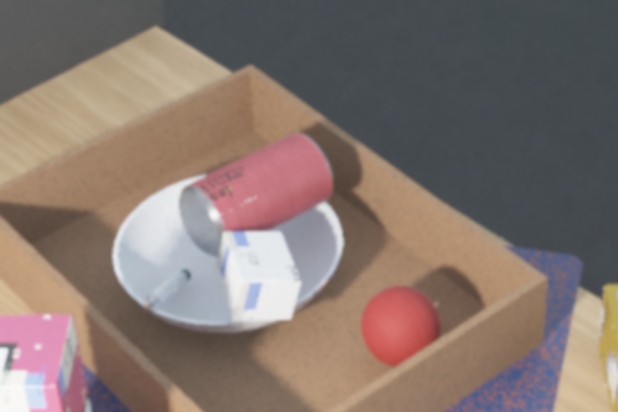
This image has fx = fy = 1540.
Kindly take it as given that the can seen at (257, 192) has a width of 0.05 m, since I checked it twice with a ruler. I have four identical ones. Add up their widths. 0.2 m
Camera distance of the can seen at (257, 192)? 1.03 m
